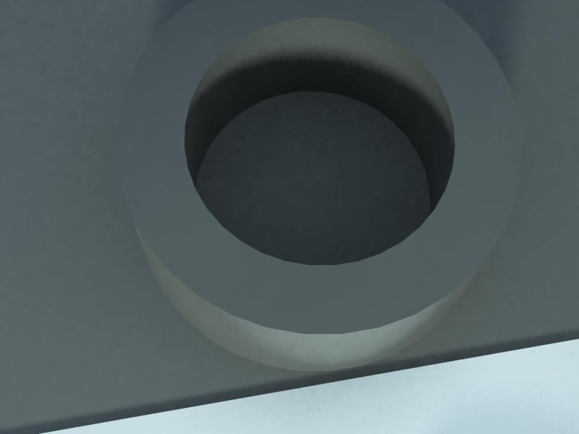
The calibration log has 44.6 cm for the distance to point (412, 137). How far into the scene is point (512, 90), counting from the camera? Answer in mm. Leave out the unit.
460
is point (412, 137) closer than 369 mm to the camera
no
